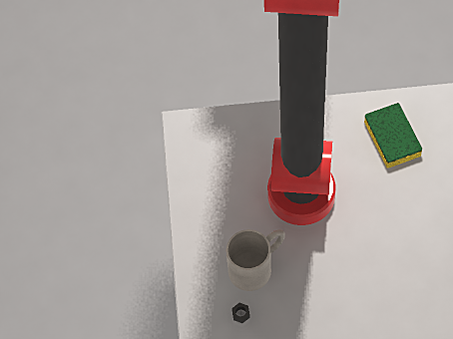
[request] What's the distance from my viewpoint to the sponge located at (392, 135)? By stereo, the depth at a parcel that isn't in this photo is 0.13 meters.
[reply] 2.28 meters or so.
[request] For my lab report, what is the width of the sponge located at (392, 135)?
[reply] Around 0.07 meters, I'd say.
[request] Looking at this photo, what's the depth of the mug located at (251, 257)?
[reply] Somewhere near 2.19 meters.
